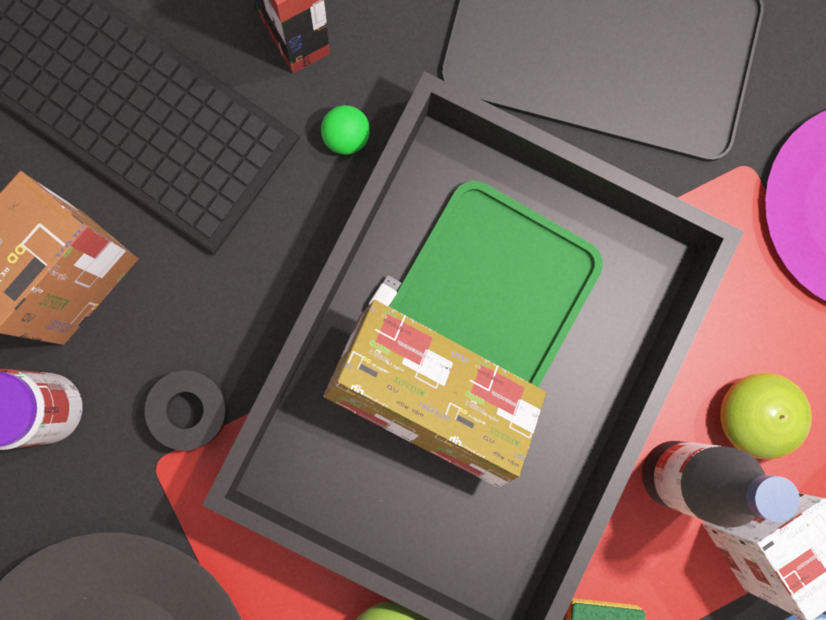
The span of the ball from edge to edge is 41 mm.
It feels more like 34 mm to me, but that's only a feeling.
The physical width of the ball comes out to 41 mm.
